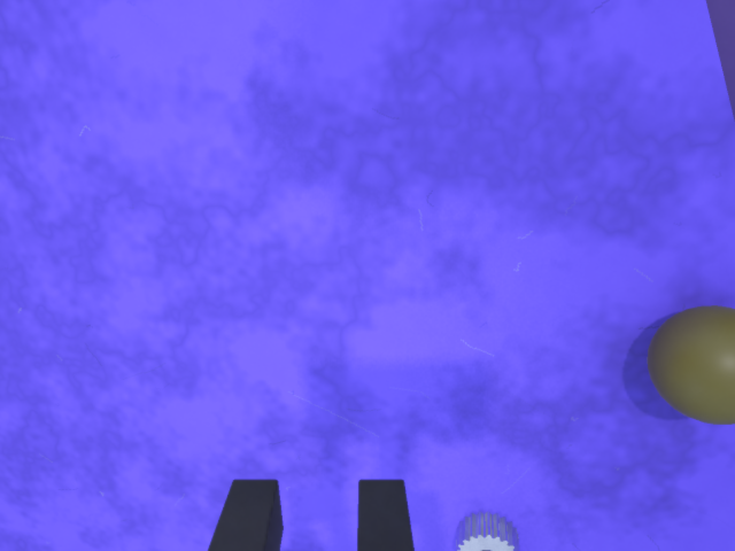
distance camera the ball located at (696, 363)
~167 mm

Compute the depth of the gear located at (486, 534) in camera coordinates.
~237 mm

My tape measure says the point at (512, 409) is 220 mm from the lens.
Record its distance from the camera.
220 mm

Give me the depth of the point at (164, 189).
~213 mm

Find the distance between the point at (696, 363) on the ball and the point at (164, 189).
~198 mm

